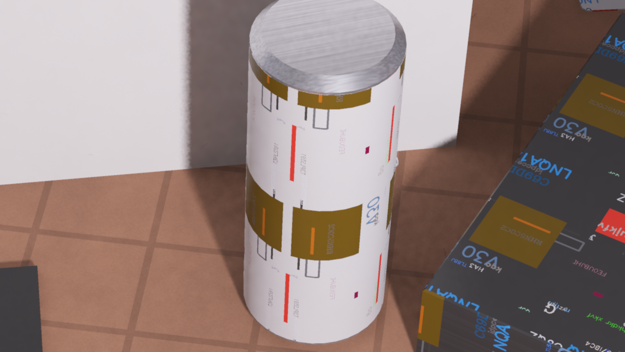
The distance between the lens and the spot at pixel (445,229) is 0.852 metres.
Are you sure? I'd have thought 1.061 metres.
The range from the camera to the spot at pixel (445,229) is 0.852 metres.
